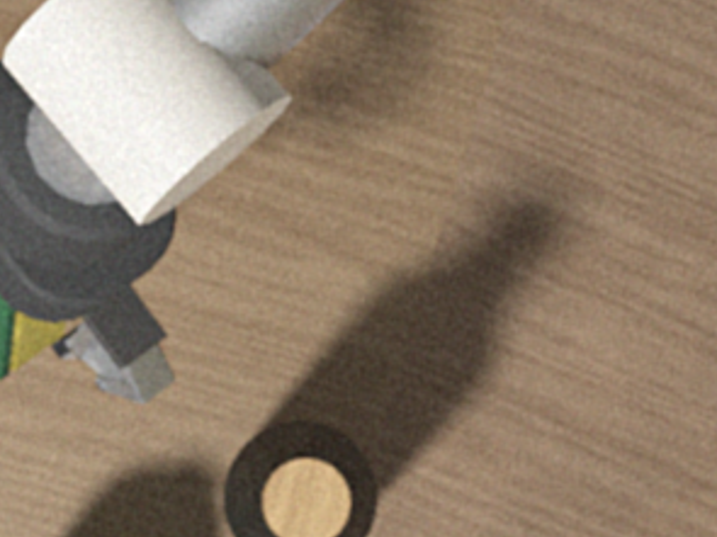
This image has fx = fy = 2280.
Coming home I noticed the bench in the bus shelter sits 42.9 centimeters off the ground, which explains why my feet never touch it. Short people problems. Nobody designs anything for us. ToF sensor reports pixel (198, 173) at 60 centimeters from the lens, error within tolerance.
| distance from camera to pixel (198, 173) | 60 centimeters. |
